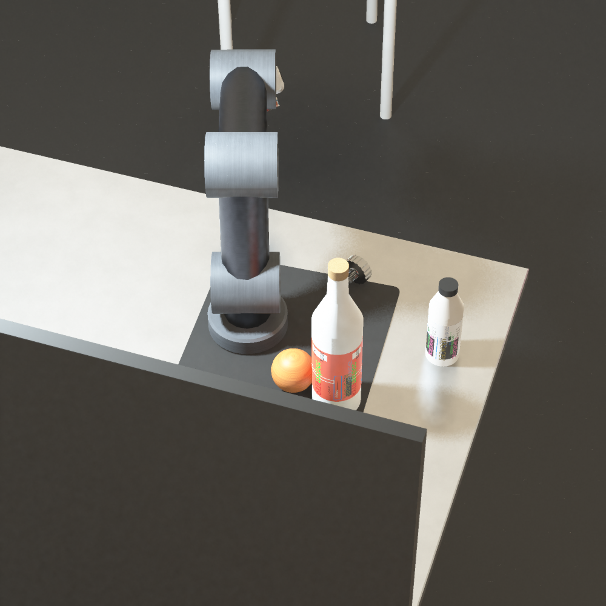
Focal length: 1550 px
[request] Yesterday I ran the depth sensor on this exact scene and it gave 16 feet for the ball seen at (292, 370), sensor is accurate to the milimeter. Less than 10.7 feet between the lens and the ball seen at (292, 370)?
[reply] no
